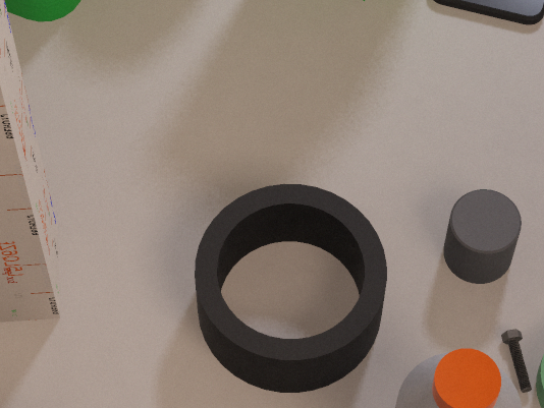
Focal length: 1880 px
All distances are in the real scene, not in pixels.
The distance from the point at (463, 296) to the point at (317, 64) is 163 mm.
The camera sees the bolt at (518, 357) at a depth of 991 mm.
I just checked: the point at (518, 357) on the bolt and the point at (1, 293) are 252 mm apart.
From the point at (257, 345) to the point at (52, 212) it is 128 mm.
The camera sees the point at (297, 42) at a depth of 1002 mm.
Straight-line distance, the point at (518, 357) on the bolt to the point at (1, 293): 252 mm.
